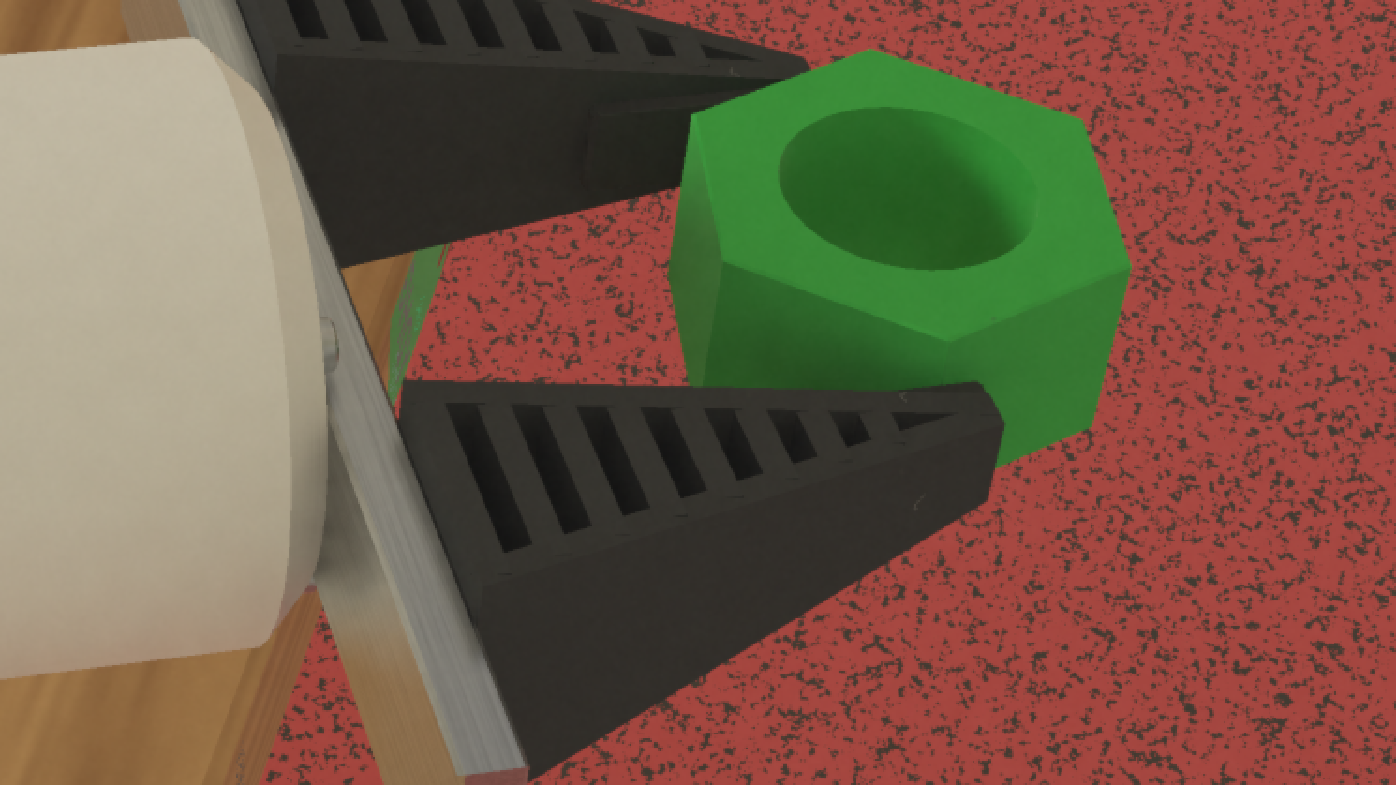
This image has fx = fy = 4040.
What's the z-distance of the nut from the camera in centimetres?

40 centimeters or so.

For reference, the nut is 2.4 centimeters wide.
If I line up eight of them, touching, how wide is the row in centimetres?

Going by the figure you gave, it's 19.2 centimeters.

